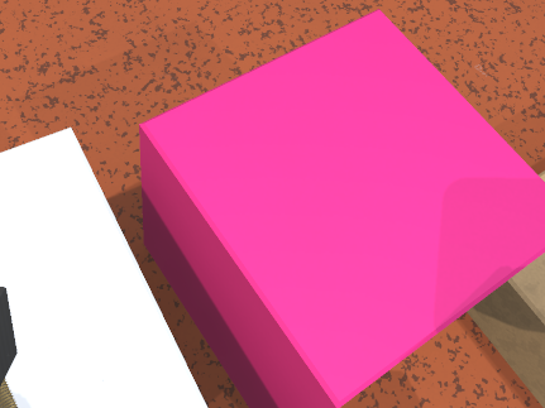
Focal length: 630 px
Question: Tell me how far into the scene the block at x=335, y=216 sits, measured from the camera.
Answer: 11.4 centimeters.

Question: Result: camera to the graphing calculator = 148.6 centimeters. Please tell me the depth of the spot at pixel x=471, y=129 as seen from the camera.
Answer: 12.8 centimeters.

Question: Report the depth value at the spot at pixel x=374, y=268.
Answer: 11.1 centimeters.

